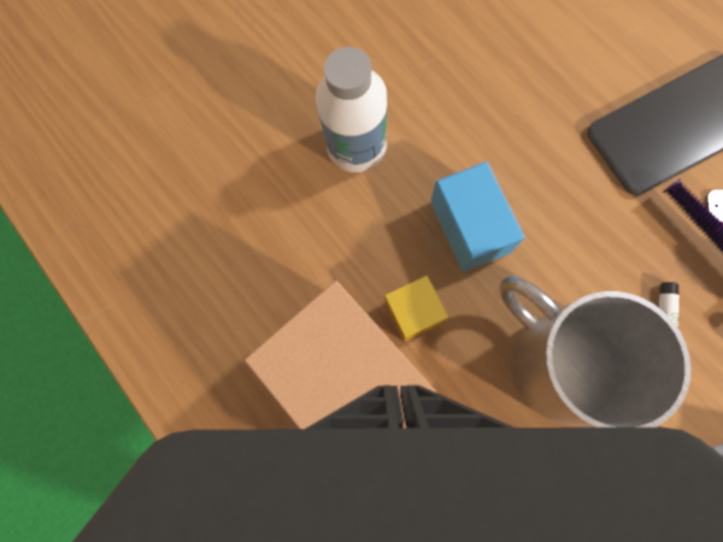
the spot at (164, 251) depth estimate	16.5 inches
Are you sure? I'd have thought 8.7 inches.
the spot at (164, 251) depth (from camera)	16.5 inches
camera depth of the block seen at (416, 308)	14.5 inches
